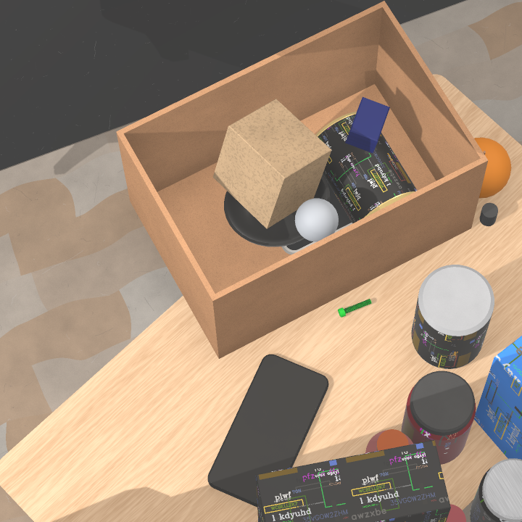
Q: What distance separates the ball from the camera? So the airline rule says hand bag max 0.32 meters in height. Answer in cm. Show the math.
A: True size: about 4.2 cm
Endpoints: (296, 228), (335, 209)
Size in the image = sqrt((335 - 296)^2 + (228 - 209)^2) = 43 px
Focal length: about 1820 px
Distance = focal length * true size / size in the image = 1820 * 4.2 / 43 = 177.8 cm
